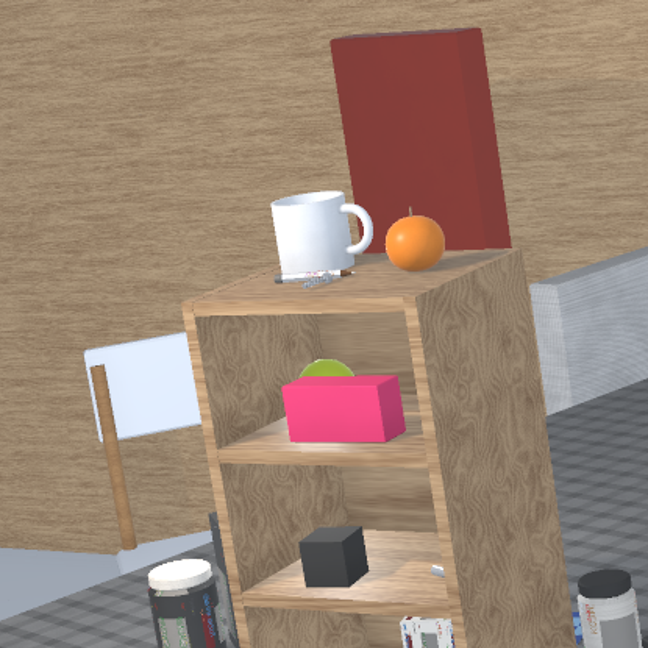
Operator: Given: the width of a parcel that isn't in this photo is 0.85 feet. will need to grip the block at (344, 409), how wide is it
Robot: 0.2 feet
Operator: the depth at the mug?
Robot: 8.1 feet
